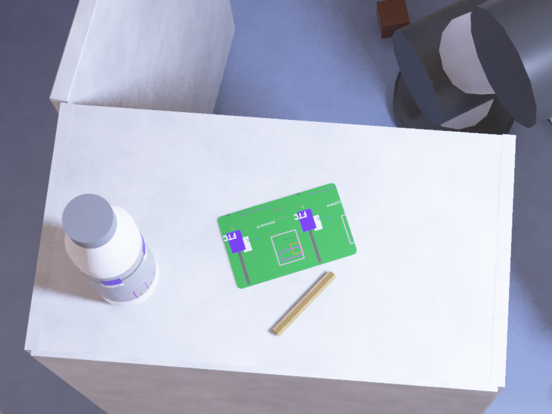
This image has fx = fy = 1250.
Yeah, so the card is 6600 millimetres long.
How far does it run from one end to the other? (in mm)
Roughly 86 millimetres. The 6600 millimetres figure must have the wrong number or unit.
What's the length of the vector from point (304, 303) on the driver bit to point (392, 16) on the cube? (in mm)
~685 millimetres
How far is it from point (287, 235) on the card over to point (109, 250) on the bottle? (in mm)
~155 millimetres
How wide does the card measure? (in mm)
~53 millimetres
